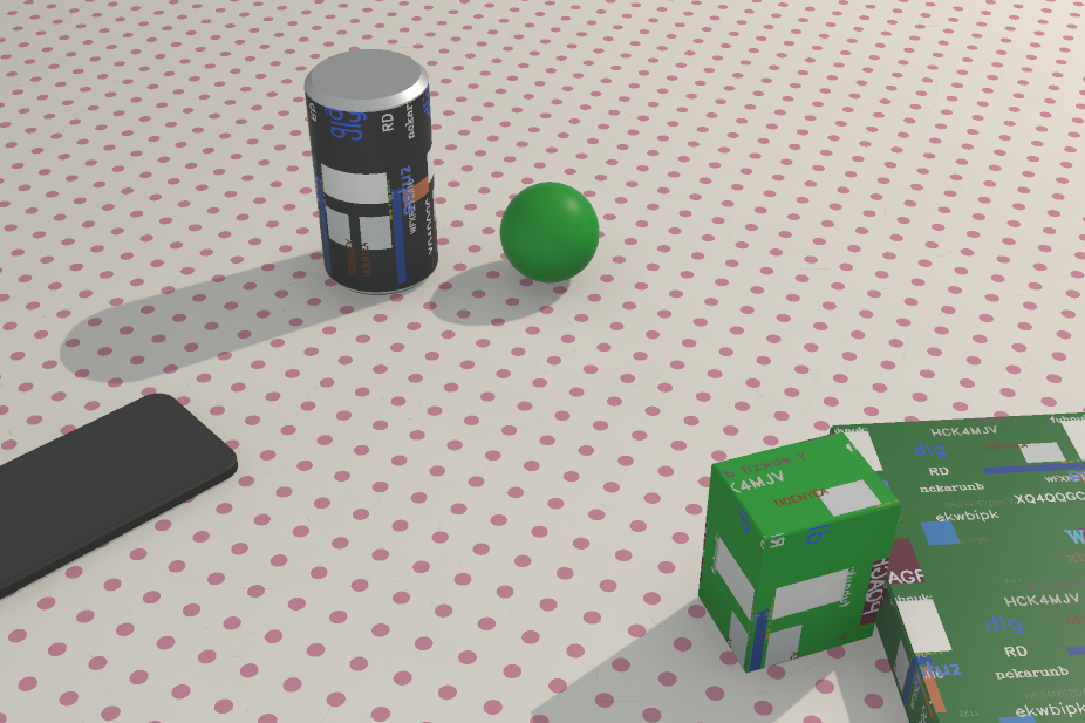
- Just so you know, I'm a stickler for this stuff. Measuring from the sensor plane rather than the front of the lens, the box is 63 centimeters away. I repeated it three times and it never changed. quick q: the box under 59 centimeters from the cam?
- no
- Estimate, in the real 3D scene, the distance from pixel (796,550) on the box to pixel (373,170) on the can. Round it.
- 36 centimeters
